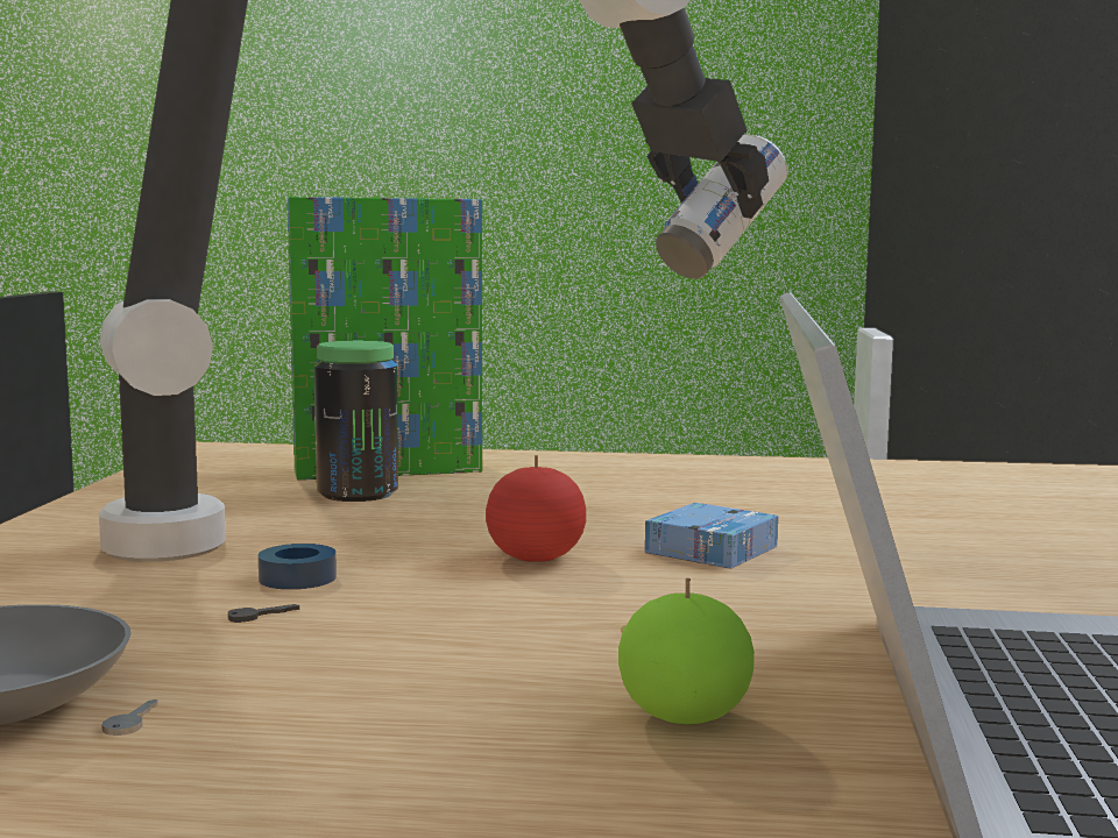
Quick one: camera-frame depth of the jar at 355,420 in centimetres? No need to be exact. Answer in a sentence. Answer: The jar at 355,420 has a depth from the camera of 112 cm.
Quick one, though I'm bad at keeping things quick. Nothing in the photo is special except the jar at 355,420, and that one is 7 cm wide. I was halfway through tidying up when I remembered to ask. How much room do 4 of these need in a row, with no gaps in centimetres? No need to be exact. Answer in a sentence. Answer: That comes to 28 cm.
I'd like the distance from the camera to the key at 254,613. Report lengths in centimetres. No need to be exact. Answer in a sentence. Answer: In camera coordinates, the key at 254,613 has a depth of 75 cm.
